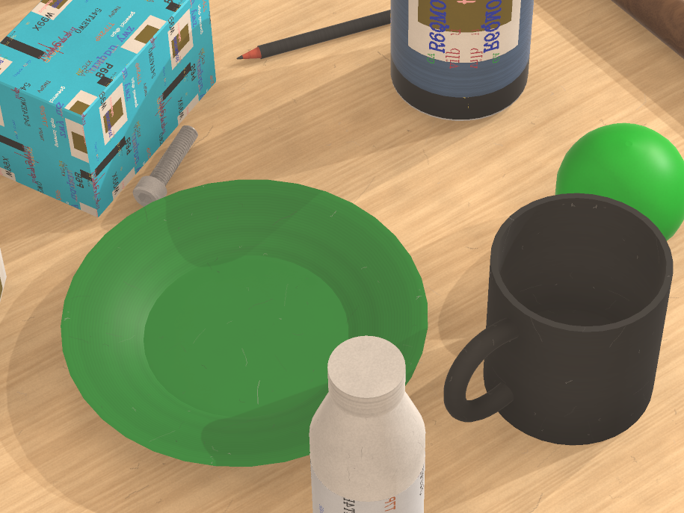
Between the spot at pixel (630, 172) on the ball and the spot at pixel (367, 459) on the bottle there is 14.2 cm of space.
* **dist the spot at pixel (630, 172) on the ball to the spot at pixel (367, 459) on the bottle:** 14.2 cm
